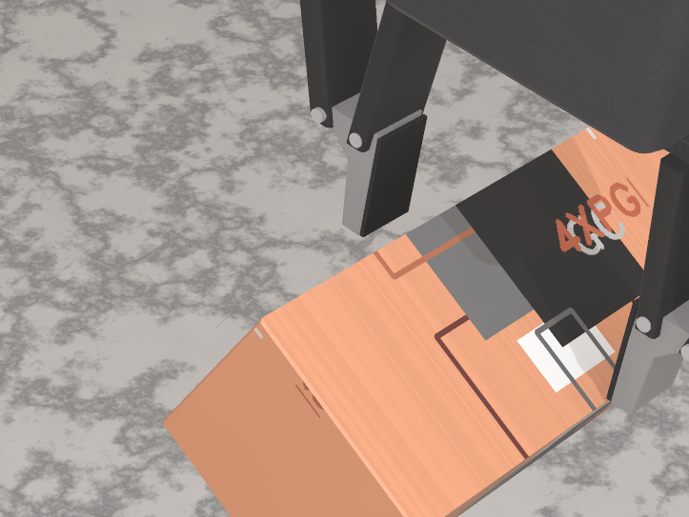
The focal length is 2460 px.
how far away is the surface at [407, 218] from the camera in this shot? 212 cm
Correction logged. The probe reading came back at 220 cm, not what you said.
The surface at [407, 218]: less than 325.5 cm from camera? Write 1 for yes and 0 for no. 1
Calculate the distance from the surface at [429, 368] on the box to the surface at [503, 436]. 2.8 cm
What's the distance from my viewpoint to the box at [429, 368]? 68.3 cm
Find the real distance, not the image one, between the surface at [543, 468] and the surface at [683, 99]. 131.2 cm
